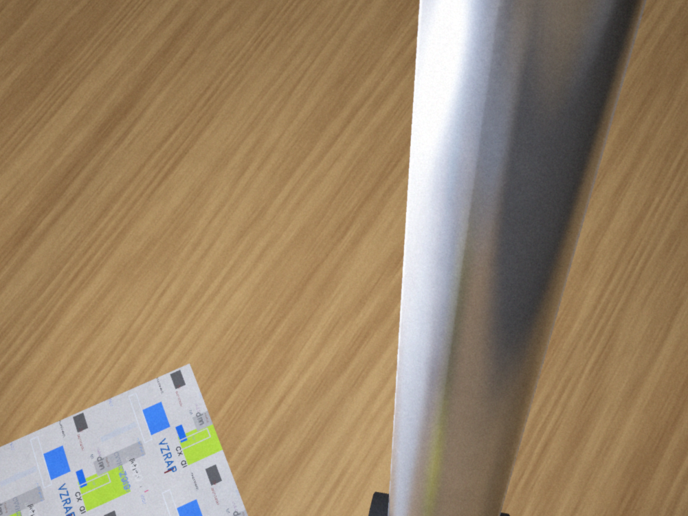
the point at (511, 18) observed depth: 17 cm
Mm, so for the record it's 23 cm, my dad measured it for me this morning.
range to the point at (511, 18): 23 cm
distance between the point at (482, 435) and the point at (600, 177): 58 cm
